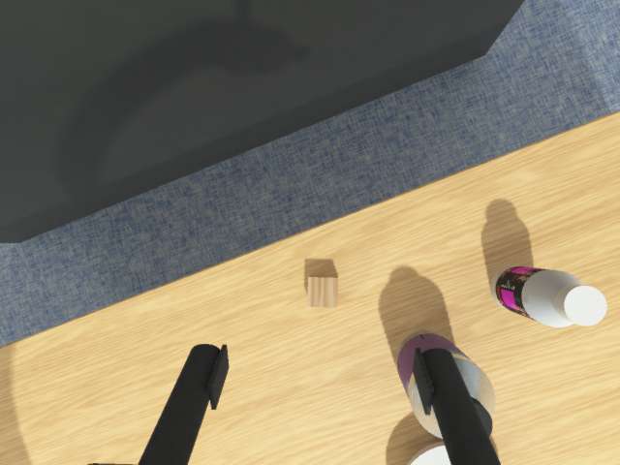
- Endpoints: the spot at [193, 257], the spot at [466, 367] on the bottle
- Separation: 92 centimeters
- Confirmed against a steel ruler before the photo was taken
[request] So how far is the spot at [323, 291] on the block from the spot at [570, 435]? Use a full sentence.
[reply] The Euclidean distance from the spot at [323, 291] on the block to the spot at [570, 435] measures 28.5 centimeters.
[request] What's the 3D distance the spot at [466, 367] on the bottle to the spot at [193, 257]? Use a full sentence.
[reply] The vector from the spot at [466, 367] on the bottle to the spot at [193, 257] has a length of 92 centimeters.
